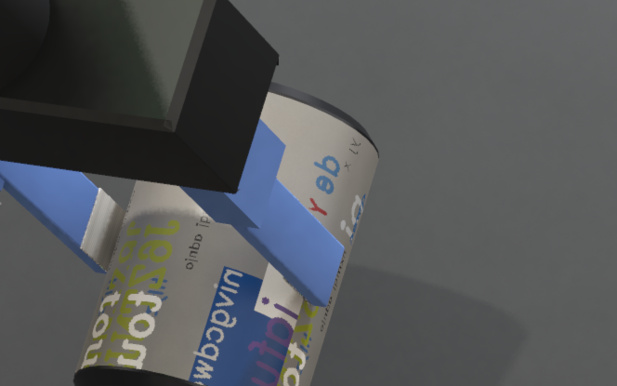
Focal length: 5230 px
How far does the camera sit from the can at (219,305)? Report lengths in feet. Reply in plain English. 5.5 ft, roughly.
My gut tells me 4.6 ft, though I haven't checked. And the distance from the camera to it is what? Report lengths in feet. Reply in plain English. I'd estimate 5.5 ft.
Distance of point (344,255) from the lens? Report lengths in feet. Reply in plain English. The camera is 5.6 ft from point (344,255).
